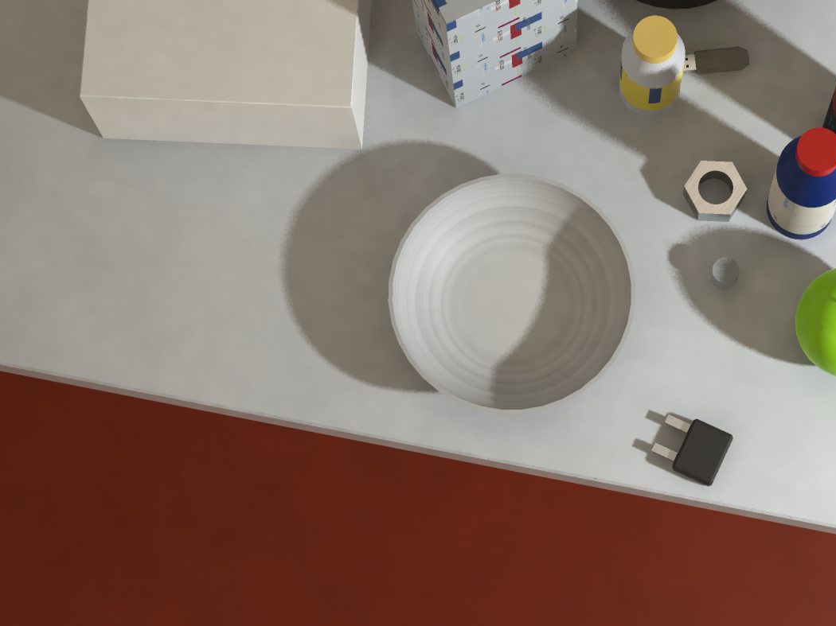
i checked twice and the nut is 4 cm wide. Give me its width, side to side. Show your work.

True size = 4.0 cm (from the question)
No estimate is needed, so the answer is 4.0 cm.
